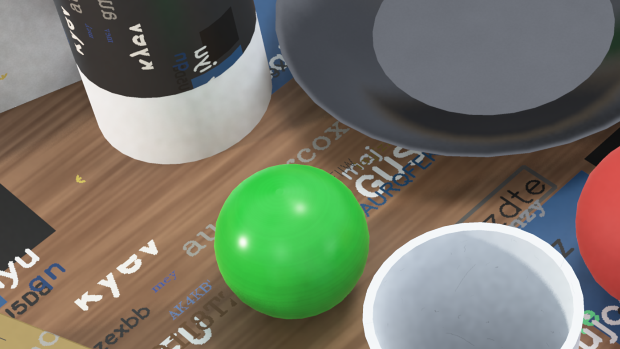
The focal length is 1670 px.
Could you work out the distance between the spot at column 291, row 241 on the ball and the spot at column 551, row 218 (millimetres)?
113
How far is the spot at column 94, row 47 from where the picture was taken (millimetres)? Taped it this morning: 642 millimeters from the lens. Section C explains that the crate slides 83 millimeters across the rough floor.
642
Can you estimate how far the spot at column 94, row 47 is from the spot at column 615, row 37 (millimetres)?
214
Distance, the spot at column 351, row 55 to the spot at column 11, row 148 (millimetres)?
148
